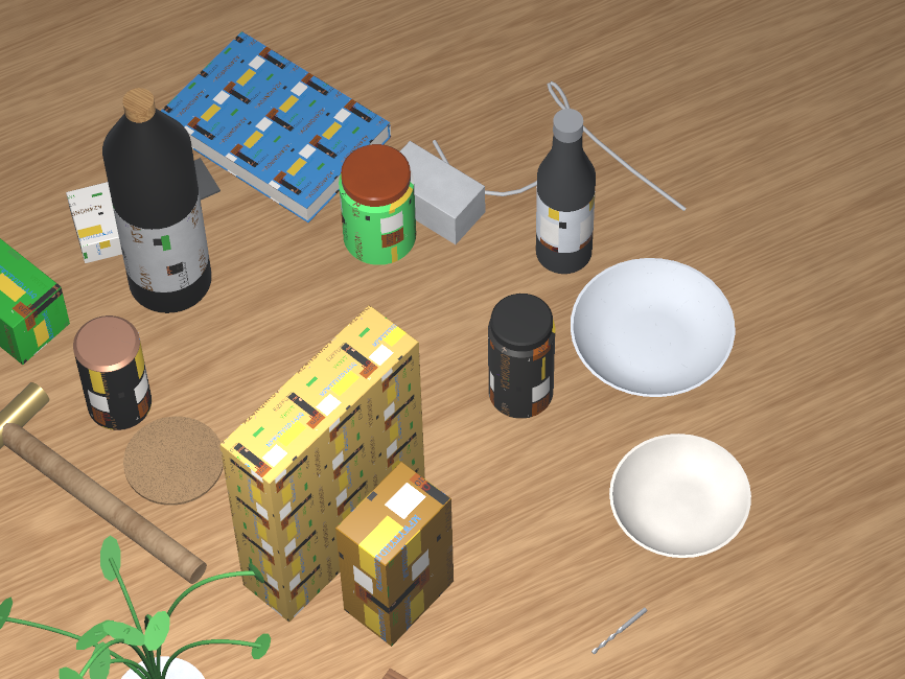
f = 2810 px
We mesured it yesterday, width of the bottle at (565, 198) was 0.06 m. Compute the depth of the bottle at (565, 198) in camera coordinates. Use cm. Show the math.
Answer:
Actual size ≈ 6.0 cm, as given
Edge pixels: (538, 190), (595, 192)
Size in pixels = √((595 - 538)² + (192 - 190)²) = 57 px
Depth = focal length · actual size / size in pixels = 2810 · 6.0 / 57 = 295.8 cm
